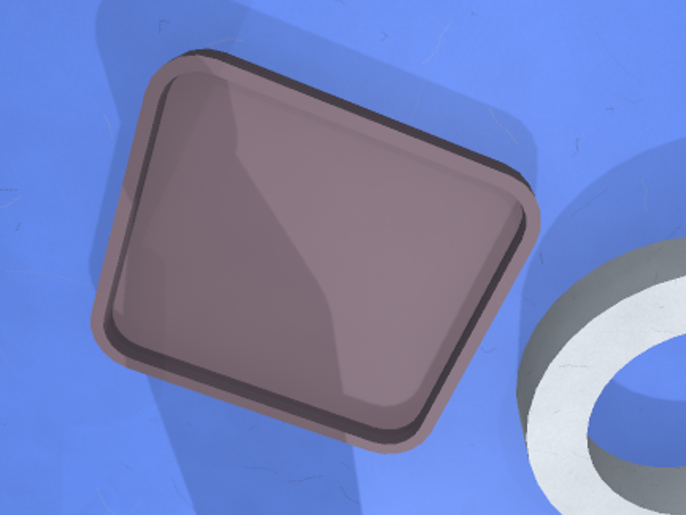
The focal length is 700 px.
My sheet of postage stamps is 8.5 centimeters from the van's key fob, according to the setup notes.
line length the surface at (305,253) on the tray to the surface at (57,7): 10.3 centimeters.
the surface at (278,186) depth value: 22.1 centimeters.
